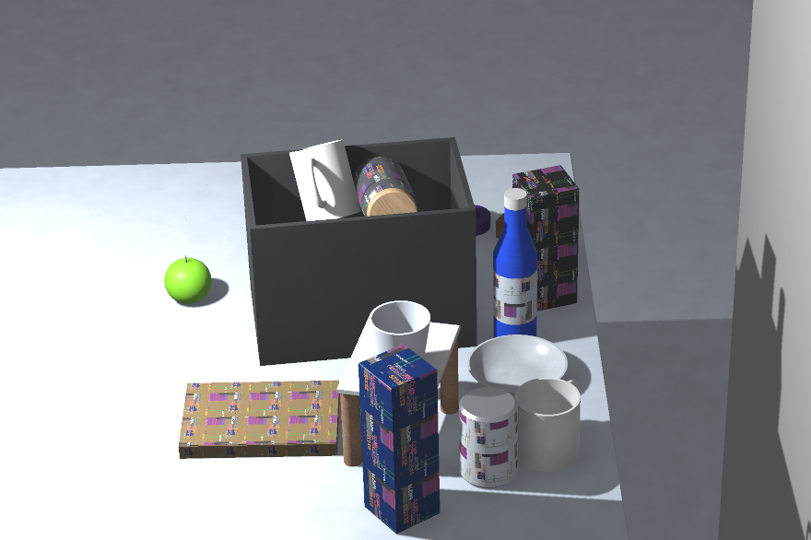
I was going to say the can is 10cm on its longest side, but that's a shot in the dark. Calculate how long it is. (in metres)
approximately 0.13 m
